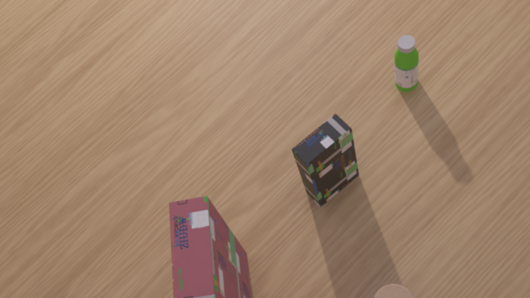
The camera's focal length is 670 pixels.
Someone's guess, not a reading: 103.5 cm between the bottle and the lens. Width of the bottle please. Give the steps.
Depth ≈ 122.1 cm
Opposite edges: (394, 63), (418, 63)
Apparent size = 418 − 394 = 24 px
True size = depth × apparent size ÷ focal length = 122.1 × 24 ÷ 670 = 4.4 cm
